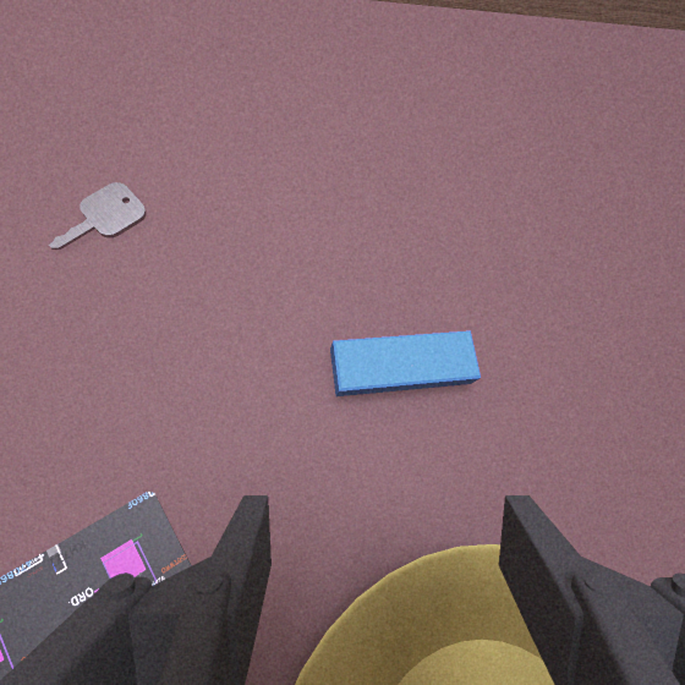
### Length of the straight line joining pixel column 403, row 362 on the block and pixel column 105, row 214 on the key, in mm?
176mm

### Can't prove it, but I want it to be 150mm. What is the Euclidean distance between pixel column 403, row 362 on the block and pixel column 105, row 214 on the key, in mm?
176mm

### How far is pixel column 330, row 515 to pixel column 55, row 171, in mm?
235mm

